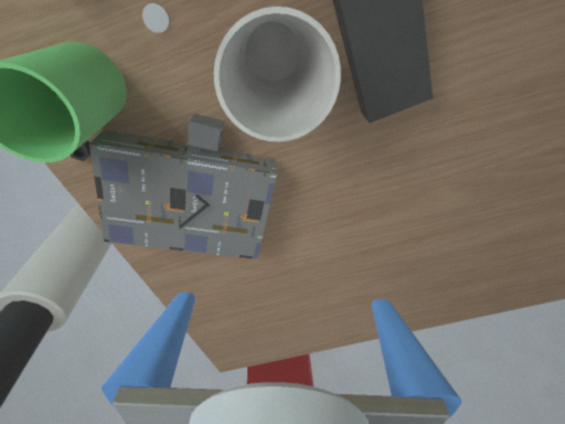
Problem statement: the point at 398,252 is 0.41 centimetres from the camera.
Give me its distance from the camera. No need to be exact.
0.41 centimetres can't be right. It looks like about 43 centimetres.
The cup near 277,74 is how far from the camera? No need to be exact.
28 centimetres
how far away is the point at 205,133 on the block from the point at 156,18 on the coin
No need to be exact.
10 centimetres
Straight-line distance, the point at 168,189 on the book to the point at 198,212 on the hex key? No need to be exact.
4 centimetres
